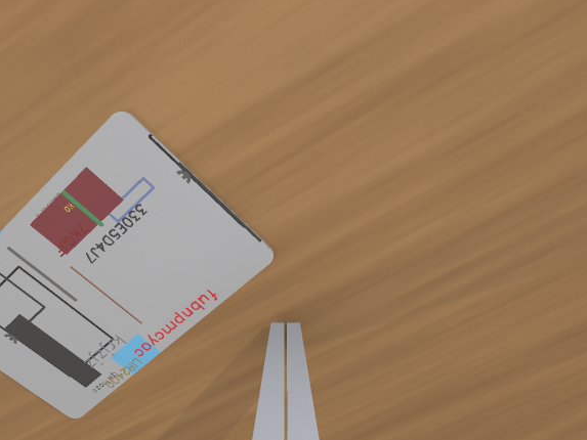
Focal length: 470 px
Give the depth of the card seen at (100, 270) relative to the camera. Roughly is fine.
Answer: 13 cm
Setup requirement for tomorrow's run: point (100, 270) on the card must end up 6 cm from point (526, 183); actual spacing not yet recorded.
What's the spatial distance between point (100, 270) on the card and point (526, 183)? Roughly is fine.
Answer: 11 cm
